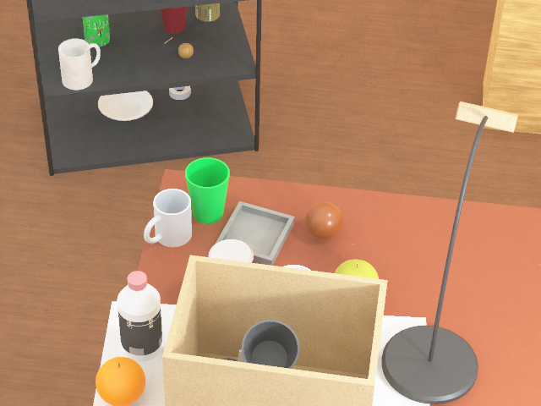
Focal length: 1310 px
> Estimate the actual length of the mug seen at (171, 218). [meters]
~0.1m
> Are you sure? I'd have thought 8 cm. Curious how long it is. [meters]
~0.1m
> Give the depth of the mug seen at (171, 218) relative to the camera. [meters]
~2.25m
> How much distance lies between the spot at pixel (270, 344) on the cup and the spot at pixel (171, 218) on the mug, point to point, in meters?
~0.36m
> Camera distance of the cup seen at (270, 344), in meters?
~1.99m
